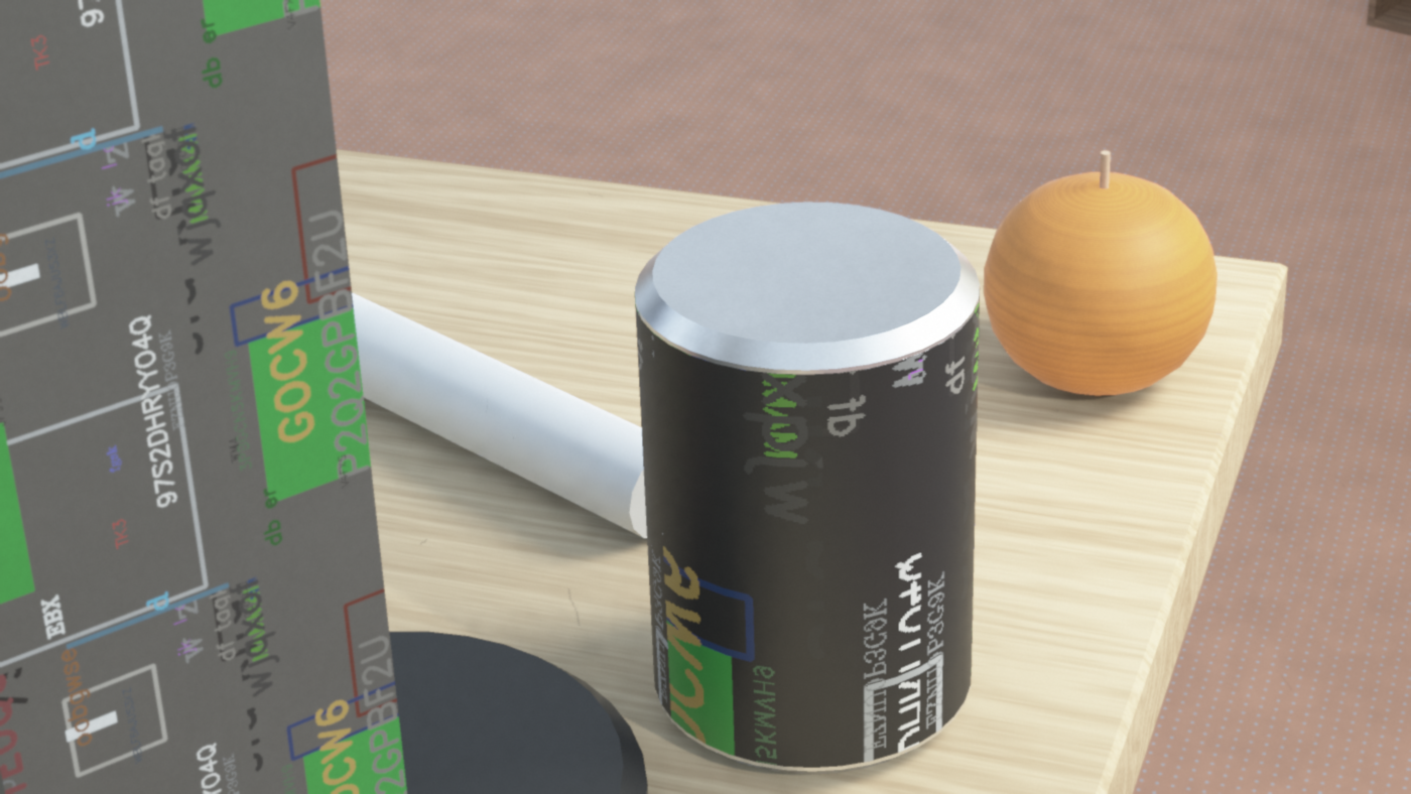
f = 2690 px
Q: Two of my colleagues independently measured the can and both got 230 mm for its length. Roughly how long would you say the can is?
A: 230 mm.
